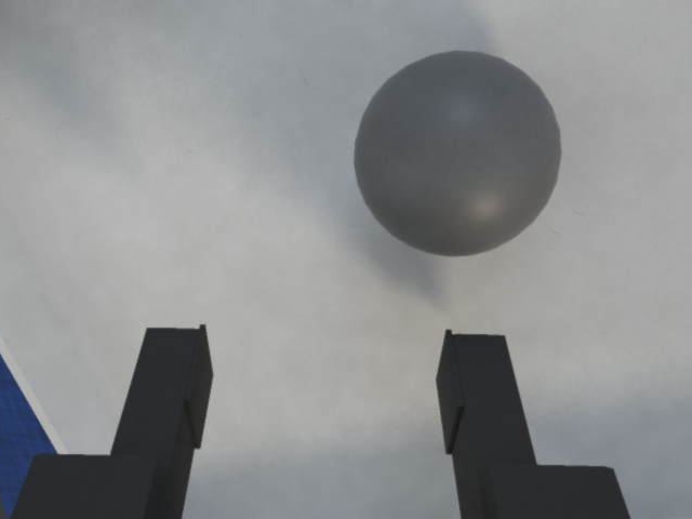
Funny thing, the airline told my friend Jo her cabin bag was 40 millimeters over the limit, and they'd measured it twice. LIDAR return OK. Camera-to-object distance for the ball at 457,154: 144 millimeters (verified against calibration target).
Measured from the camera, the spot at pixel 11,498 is 336 millimeters away.
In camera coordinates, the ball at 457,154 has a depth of 144 millimeters.
